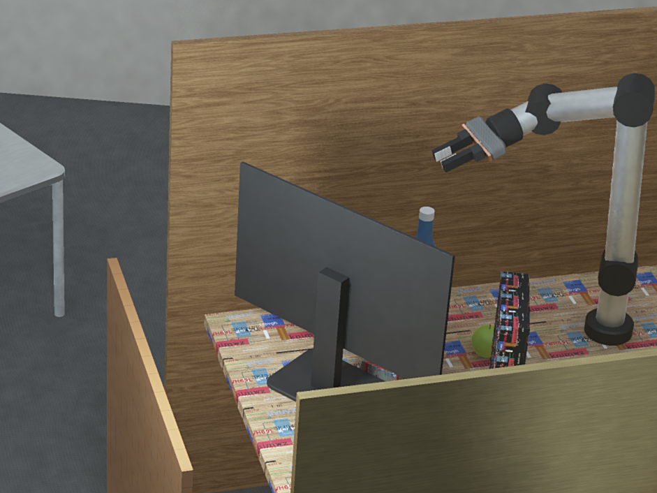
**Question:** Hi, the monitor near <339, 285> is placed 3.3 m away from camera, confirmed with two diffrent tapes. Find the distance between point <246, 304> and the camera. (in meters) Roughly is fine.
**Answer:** 4

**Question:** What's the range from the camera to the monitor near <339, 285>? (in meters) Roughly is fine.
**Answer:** 3.3

